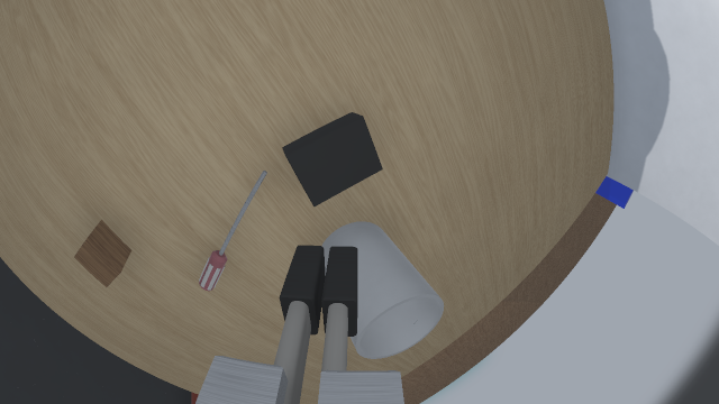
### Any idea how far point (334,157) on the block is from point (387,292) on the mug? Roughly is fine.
About 0.1 m.

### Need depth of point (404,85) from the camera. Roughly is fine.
Somewhere near 0.2 m.

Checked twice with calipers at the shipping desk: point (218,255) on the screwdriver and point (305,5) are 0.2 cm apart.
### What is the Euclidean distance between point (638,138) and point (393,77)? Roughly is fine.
Somewhere around 0.66 m.

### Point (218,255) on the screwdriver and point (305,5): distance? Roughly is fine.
It looks closer to 0.2 m, so I'd double-check that 0.2 cm.

